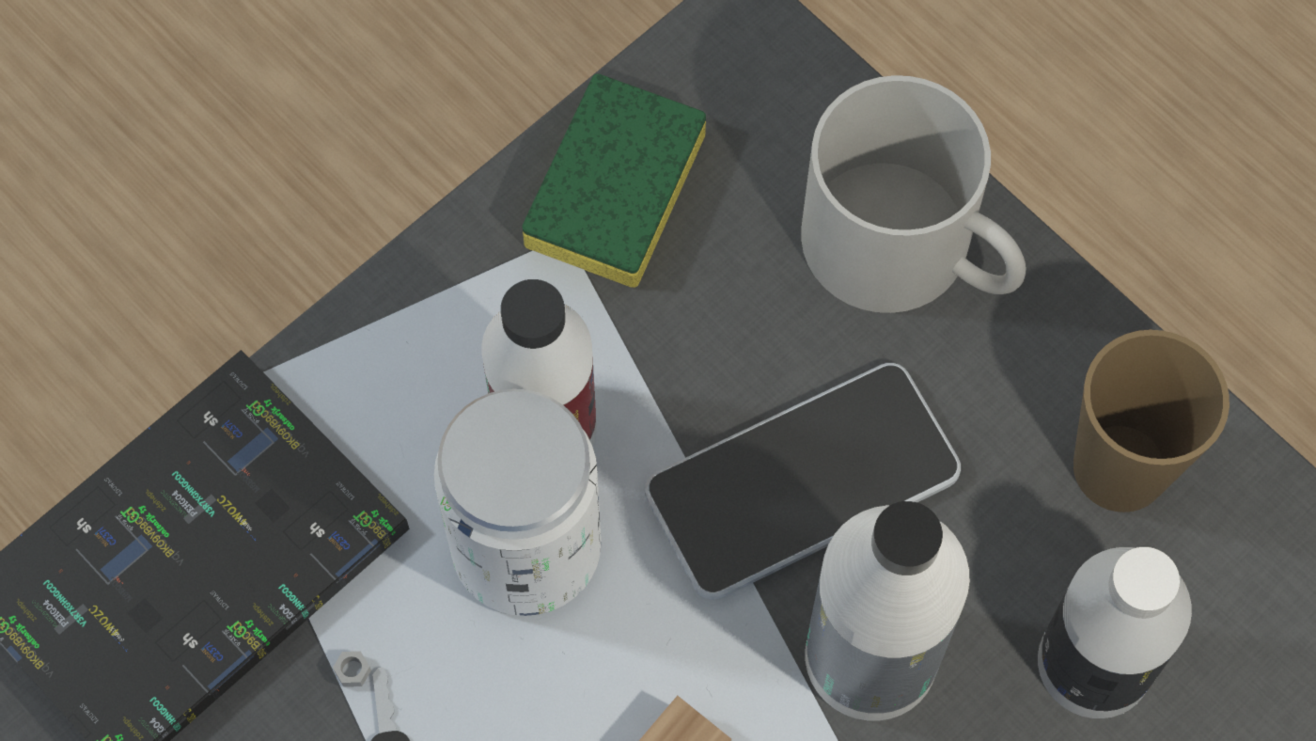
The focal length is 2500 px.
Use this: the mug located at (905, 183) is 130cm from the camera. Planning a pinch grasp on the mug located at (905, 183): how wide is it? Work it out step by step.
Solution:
Distance from the camera ≈ 130.0 cm (as stated)
Endpoints: (804, 209), (987, 177)
Size in pixels = √((987 - 804)² + (209 - 177)²) = 186 px
Physical size = distance from the camera · size in pixels / focal length = 130.0 · 186 / 2500 = 9.7 cm
